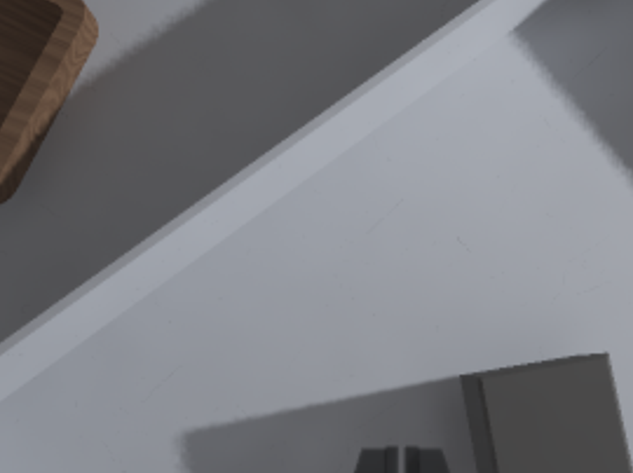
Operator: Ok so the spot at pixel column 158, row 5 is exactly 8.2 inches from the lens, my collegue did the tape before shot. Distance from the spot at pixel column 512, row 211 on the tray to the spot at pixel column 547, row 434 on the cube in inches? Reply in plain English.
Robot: It comes to 2.1 inches.
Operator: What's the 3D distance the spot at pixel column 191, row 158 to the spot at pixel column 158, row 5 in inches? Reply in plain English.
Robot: Straight line: 1.5 inches.
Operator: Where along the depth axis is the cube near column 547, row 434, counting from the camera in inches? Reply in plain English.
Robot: 6.4 inches.
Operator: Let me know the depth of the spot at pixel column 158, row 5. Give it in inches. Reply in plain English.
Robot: It's 8.2 inches away.
